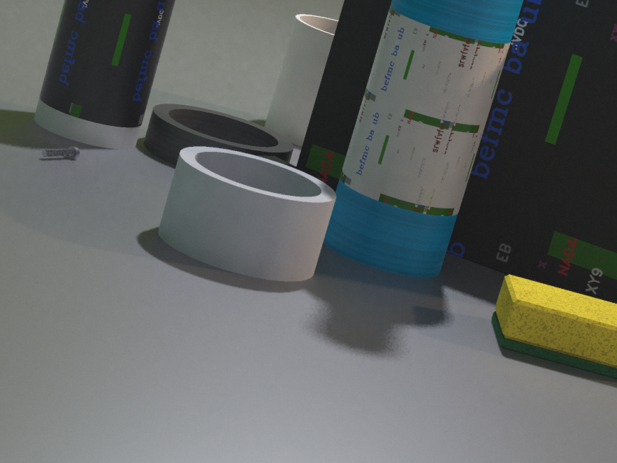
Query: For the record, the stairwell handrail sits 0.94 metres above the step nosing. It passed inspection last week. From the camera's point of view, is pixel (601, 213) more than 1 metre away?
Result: Yep.
